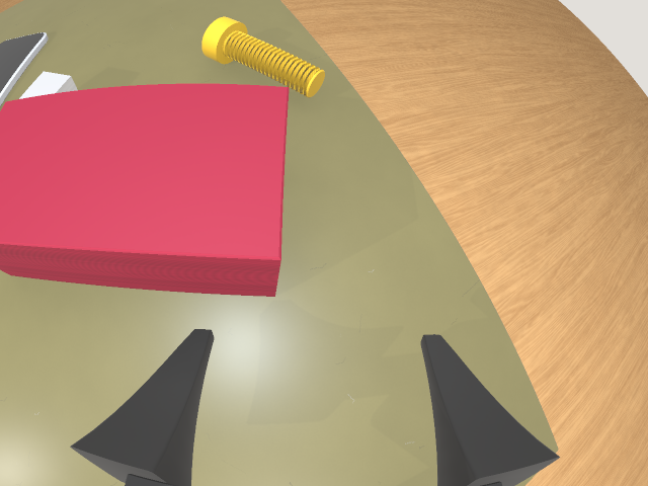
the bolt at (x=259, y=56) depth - 17.9 cm
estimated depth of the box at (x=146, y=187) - 10.2 cm
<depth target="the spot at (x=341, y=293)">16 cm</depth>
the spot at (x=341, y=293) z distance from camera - 16 cm
